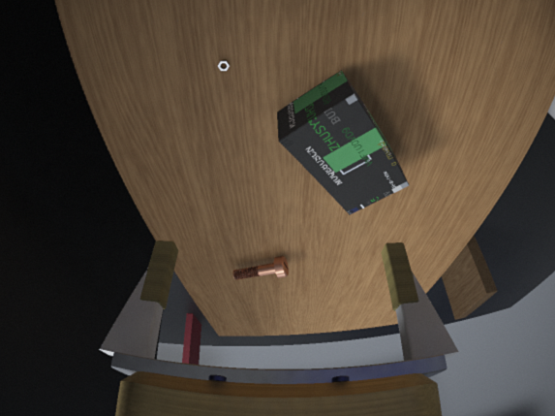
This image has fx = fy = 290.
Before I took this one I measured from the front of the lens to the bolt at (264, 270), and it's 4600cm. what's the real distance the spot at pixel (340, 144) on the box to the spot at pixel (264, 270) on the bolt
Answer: 30.3cm
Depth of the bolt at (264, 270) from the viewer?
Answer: That 4600cm doesn't fit this picture. I'd estimate 50.7cm.
